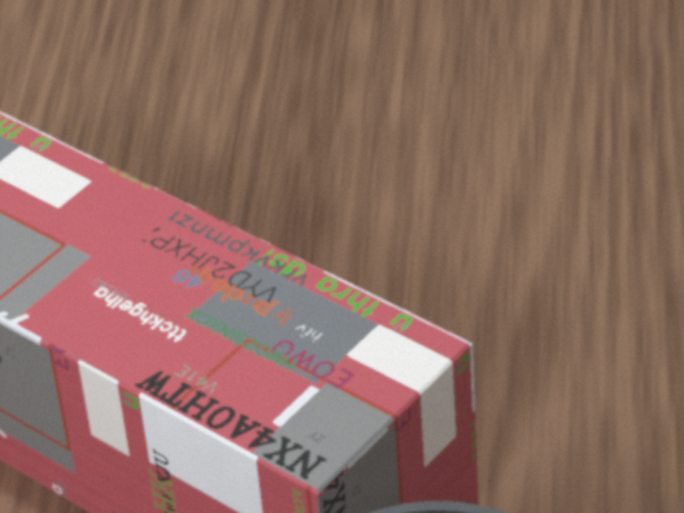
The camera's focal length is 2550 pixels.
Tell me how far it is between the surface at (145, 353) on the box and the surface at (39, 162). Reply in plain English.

Close to 0.096 metres.

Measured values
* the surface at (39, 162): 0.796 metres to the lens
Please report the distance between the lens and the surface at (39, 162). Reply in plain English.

0.796 metres.

